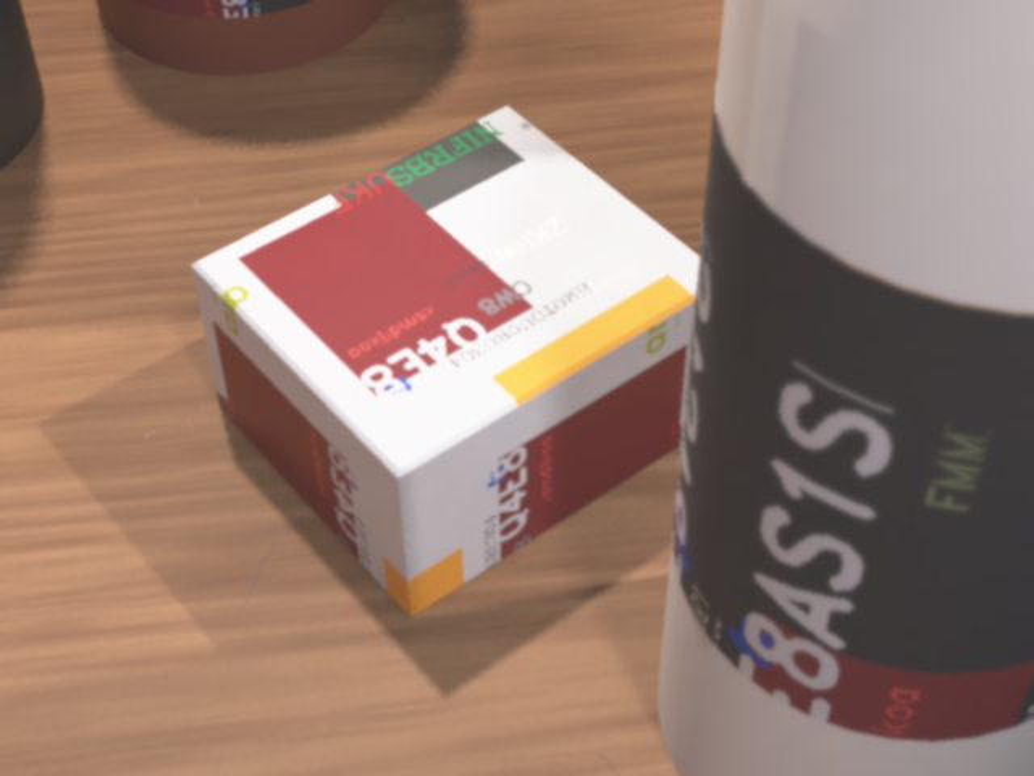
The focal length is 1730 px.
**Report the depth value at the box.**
approx. 26.5 centimeters

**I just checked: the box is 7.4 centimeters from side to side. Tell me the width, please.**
7.4 centimeters

